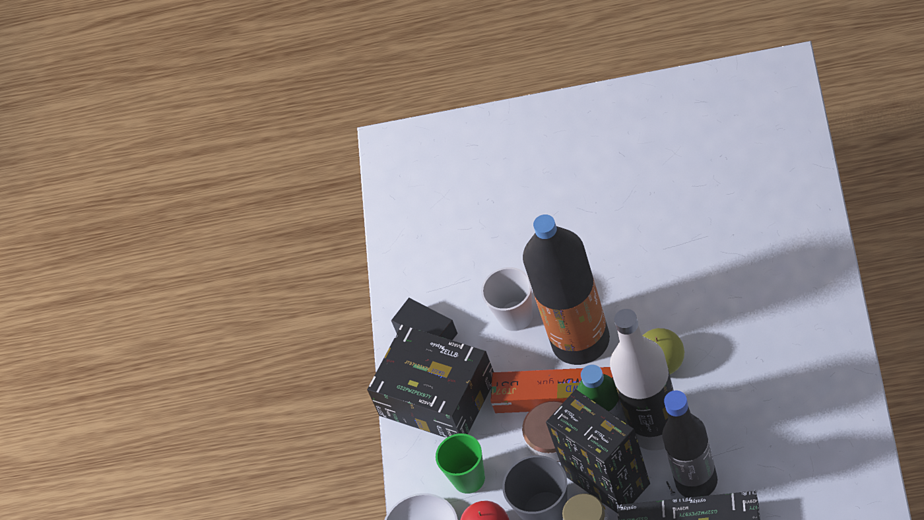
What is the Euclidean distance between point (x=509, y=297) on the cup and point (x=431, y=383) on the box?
0.21 m
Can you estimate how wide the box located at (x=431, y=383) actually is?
0.16 m
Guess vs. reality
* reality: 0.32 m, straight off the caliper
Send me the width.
0.32 m
